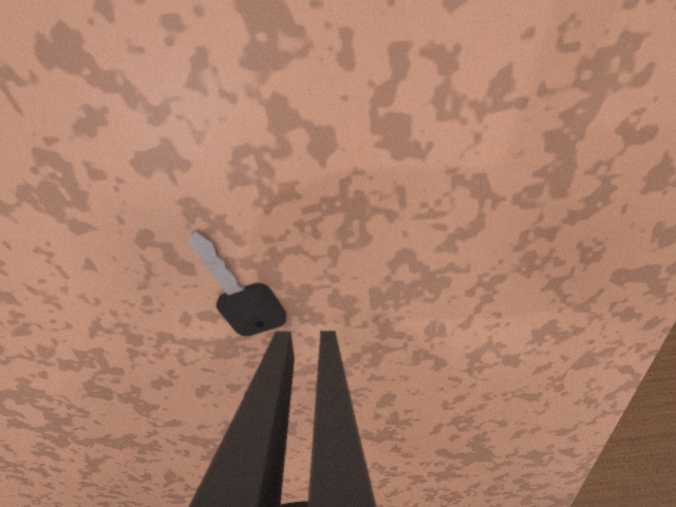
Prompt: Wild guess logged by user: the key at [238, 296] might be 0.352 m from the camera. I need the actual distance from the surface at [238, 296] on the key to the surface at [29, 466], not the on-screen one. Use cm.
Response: Taking depth into account, the surface at [238, 296] on the key and the surface at [29, 466] are 21.8 cm apart.

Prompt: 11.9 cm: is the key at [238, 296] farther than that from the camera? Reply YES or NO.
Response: YES

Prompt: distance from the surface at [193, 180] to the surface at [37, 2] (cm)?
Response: As the crow flies, the surface at [193, 180] to the surface at [37, 2] is 5.7 cm.

